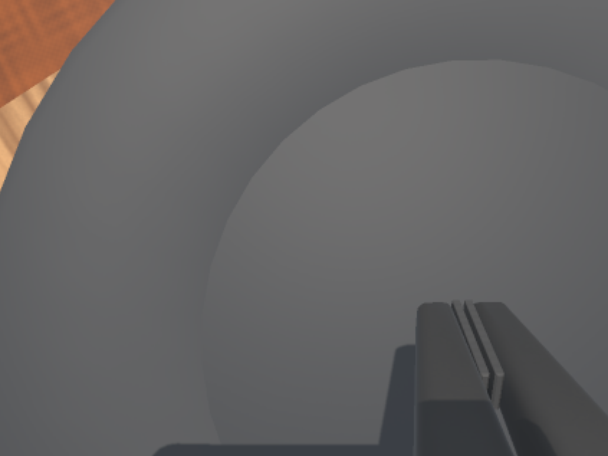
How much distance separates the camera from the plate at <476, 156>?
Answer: 17.1 cm
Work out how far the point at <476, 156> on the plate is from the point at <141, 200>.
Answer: 9.3 cm
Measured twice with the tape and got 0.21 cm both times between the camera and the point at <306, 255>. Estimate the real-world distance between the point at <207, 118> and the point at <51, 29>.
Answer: 5.8 cm
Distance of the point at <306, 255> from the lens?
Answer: That 0.21 cm doesn't fit this picture. I'd estimate 17.1 cm.
